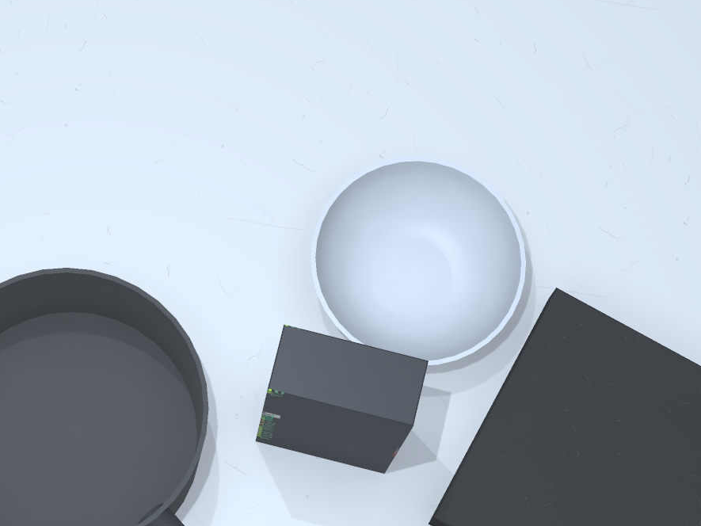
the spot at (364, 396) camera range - 1.22 m
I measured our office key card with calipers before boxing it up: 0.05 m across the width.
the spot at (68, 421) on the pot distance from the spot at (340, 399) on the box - 0.23 m
